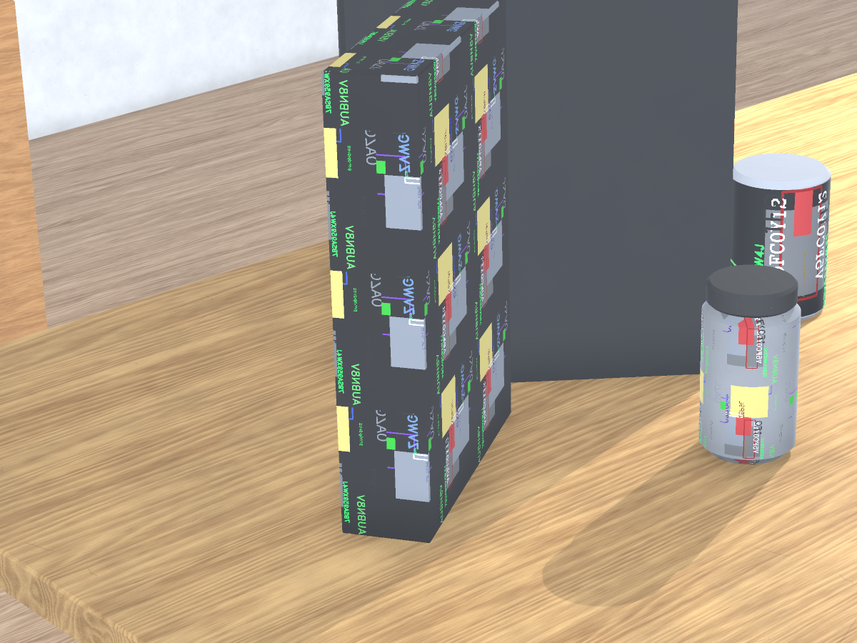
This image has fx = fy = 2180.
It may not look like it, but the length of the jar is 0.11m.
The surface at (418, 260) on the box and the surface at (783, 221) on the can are 0.37m apart.
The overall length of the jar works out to 0.11m.
